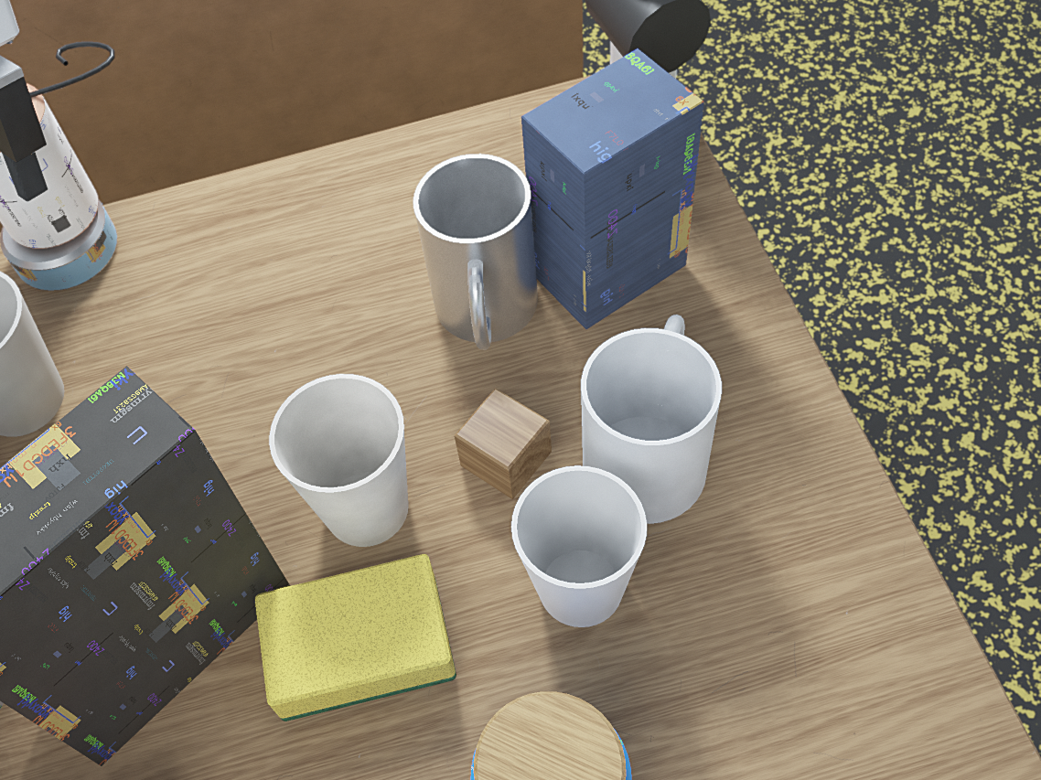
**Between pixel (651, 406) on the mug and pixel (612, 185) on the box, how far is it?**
15.3 cm.

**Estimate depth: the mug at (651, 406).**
74.9 cm.

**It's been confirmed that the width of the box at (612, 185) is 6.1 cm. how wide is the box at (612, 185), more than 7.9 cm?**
No.

